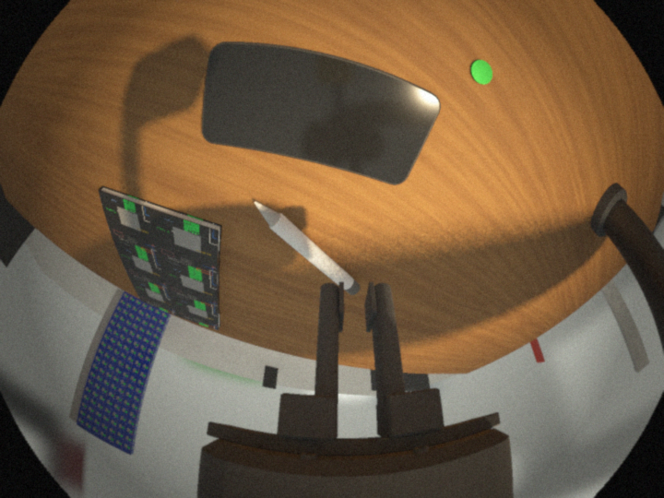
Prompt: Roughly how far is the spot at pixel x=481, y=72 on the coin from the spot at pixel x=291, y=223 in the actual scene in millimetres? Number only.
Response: 191

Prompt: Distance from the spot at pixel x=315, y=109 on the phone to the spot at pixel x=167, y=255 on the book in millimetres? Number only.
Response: 225

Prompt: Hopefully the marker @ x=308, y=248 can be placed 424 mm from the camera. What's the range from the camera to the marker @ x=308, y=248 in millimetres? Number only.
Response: 195

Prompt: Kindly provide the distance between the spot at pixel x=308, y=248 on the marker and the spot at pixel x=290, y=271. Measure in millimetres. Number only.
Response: 56

